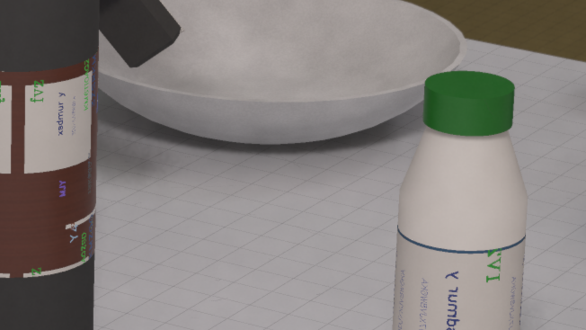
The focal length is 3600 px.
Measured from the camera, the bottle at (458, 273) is 120 cm away.
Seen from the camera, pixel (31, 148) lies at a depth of 124 cm.
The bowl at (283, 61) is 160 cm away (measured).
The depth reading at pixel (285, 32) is 161 cm.
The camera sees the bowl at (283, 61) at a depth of 160 cm.
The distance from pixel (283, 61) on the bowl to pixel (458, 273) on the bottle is 42 cm.
